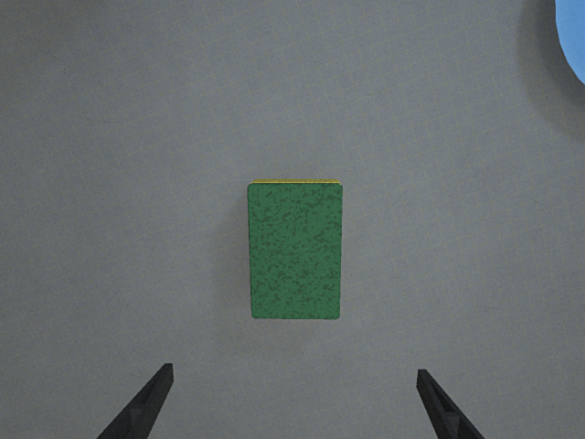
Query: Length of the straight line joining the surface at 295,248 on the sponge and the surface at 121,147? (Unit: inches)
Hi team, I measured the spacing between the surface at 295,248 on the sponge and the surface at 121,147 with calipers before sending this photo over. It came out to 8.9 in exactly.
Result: 8.9 in
